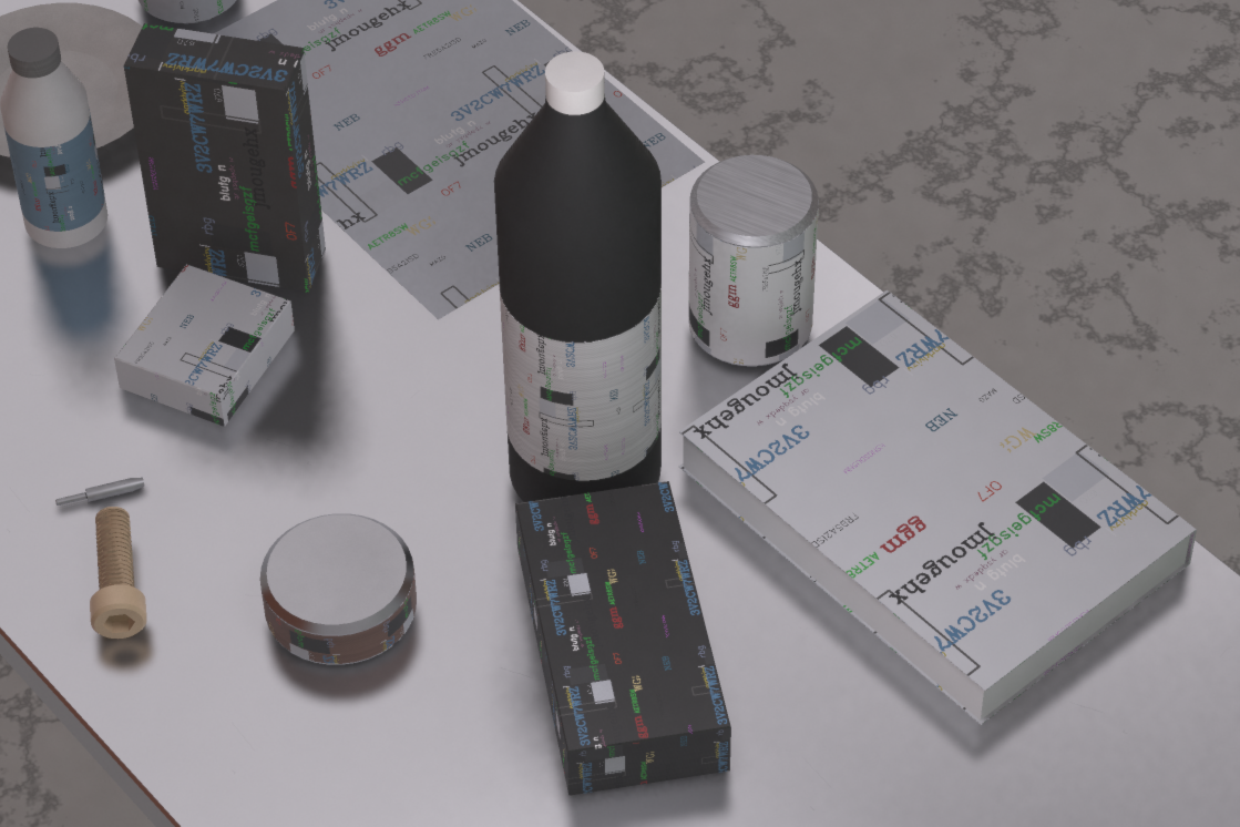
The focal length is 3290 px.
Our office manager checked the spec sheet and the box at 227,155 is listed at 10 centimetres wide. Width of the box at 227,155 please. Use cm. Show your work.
Physical size: about 10.0 cm (given)
So the width is 10.0 cm.
